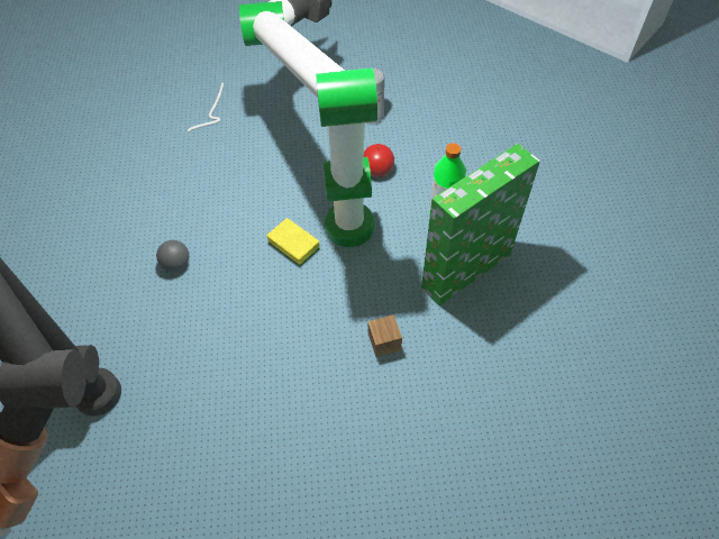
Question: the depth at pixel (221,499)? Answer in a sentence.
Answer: Along the camera's viewing axis, pixel (221,499) is 108.6 cm out.

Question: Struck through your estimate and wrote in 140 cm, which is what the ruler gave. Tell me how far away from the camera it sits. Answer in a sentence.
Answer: The distance between the lens and pixel (221,499) is 140 cm.

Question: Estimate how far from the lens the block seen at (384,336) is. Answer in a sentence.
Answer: The block seen at (384,336) sits 154 cm from the camera.

